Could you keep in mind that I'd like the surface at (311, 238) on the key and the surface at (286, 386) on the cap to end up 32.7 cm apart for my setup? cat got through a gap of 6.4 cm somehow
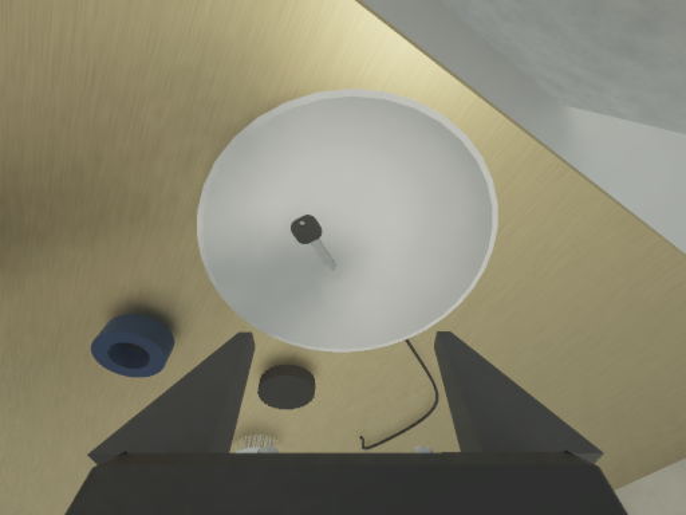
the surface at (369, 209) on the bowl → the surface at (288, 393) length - 20.1 cm
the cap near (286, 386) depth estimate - 30.3 cm
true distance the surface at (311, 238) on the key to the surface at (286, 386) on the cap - 16.2 cm
